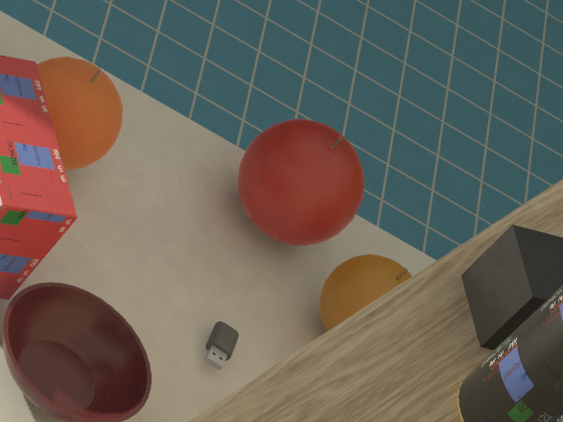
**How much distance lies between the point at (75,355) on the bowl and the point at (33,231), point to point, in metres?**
0.09 m.

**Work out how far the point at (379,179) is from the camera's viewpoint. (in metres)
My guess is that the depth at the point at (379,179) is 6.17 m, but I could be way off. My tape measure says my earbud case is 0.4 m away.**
3.07 m.

